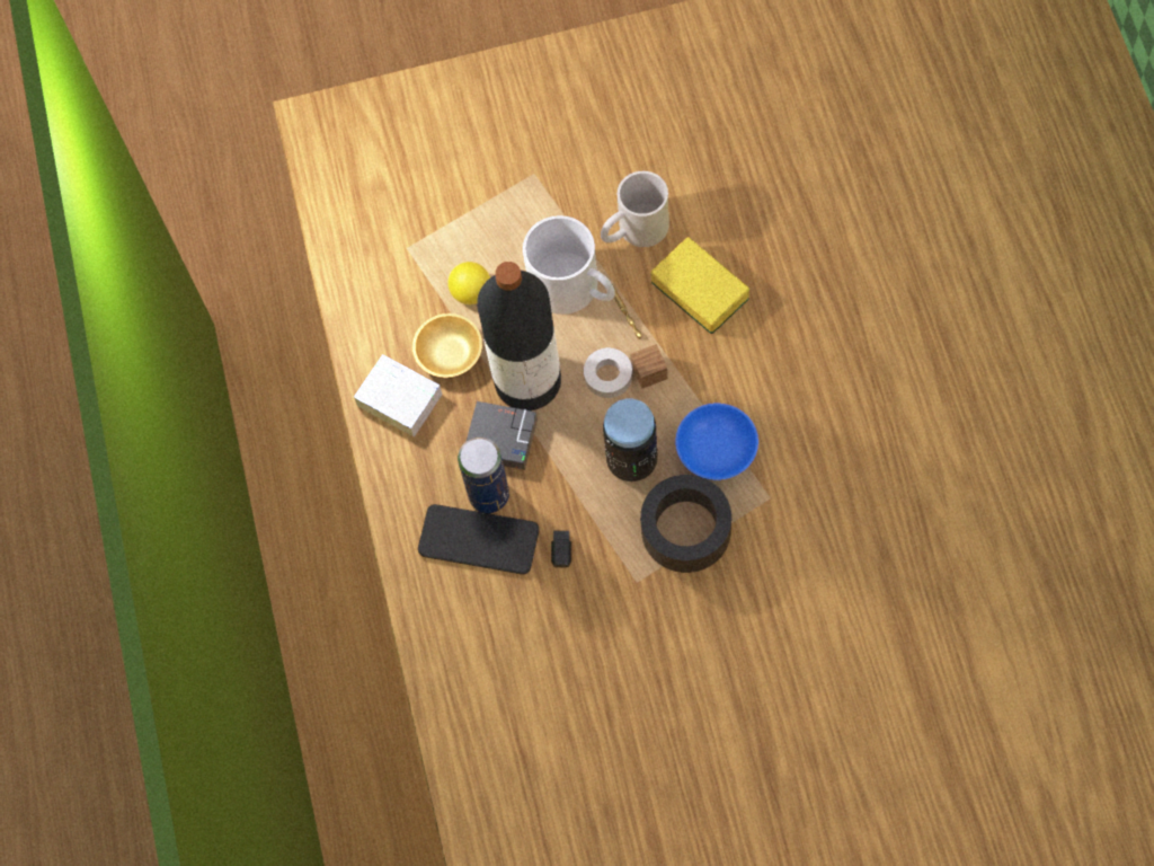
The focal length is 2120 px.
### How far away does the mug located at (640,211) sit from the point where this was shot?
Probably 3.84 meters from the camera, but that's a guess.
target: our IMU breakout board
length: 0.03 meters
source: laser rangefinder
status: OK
About 2.84 meters from the camera.

